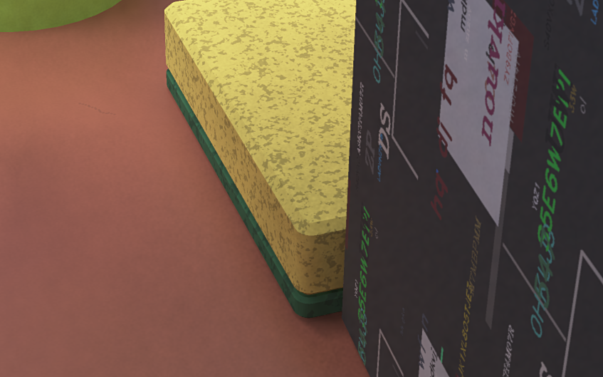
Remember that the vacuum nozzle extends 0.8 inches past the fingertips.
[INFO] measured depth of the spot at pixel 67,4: 18.4 inches
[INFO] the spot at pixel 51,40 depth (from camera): 18.2 inches
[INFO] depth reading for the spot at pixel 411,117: 11.5 inches
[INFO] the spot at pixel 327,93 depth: 15.4 inches
